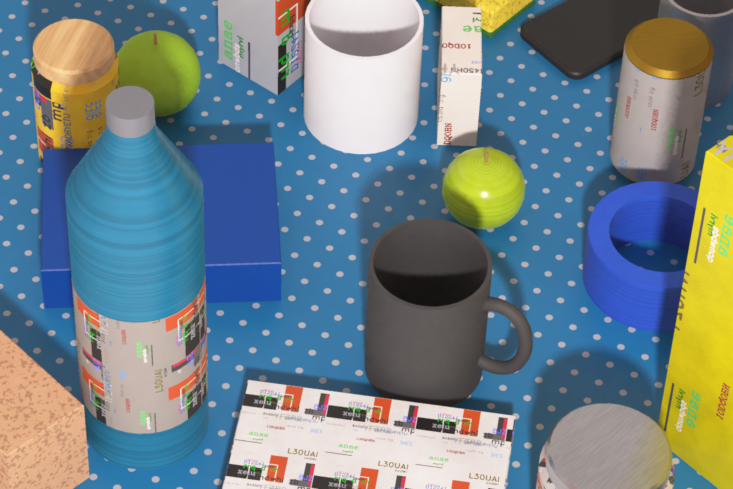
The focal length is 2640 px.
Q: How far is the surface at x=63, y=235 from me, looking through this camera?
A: ~1.91 meters.
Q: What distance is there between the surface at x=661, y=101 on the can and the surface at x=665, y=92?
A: ~0.01 meters.
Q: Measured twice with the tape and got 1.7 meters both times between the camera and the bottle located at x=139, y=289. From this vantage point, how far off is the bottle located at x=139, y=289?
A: 1.7 meters.
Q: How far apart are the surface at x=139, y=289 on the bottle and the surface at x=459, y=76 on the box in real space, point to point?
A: ~0.41 meters.
